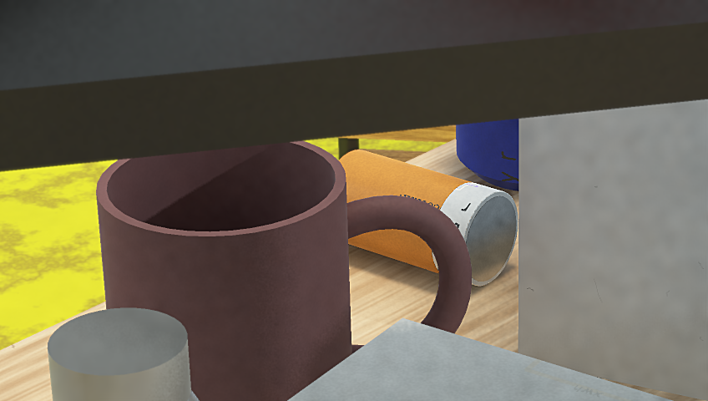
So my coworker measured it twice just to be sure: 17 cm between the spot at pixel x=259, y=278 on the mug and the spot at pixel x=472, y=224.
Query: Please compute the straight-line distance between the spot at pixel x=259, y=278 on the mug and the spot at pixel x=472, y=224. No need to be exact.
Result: The answer is 17 cm.
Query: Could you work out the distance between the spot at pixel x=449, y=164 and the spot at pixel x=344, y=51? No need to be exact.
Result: It comes to 60 cm.
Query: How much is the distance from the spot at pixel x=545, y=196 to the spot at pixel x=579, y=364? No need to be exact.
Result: Straight line: 7 cm.
